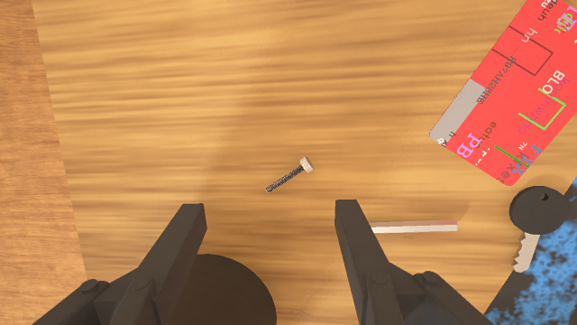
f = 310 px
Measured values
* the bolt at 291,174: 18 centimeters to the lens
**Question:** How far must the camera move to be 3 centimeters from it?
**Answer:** 15 centimeters

